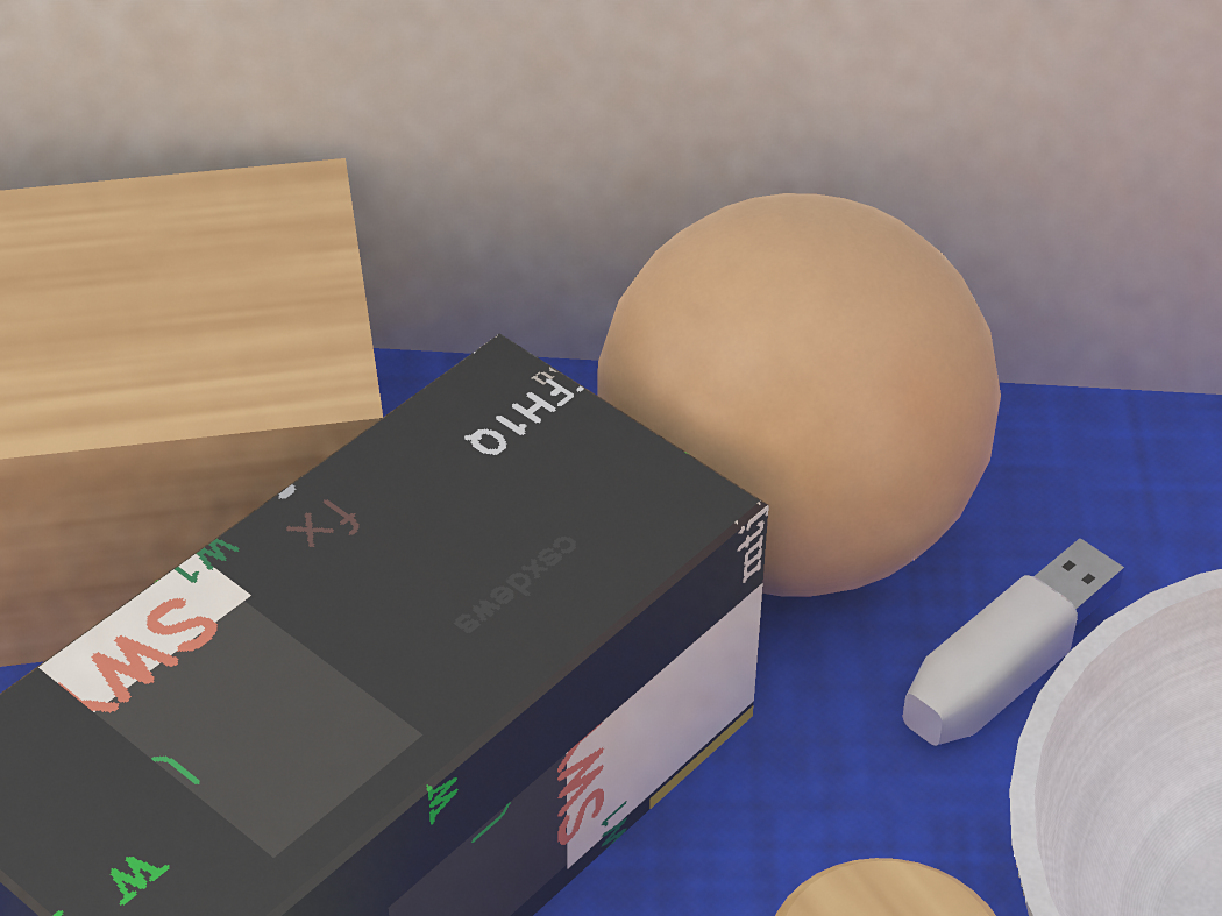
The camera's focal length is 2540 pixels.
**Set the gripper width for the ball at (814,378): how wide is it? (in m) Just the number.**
0.054

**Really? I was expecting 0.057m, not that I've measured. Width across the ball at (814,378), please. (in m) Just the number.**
0.054

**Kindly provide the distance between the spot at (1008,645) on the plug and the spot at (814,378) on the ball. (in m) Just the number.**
0.05

